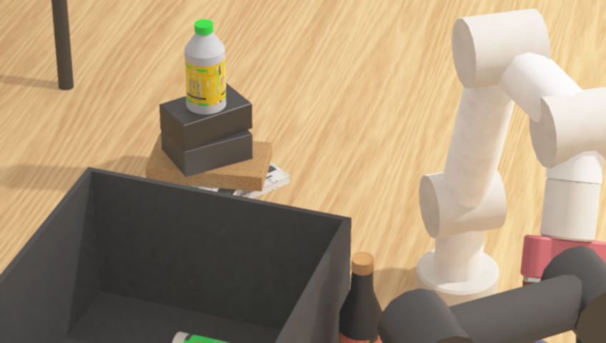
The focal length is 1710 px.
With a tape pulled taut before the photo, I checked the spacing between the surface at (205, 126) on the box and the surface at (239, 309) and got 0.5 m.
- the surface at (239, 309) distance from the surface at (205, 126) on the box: 0.5 m
